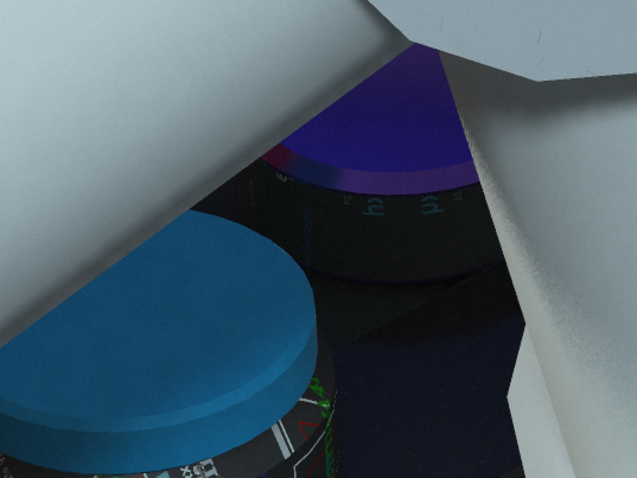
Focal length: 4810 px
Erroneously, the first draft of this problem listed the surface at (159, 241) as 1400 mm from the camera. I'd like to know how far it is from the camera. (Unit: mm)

1057

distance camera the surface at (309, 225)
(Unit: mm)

1204

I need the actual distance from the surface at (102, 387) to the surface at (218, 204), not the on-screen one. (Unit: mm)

235

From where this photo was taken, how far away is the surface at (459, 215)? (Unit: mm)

1197

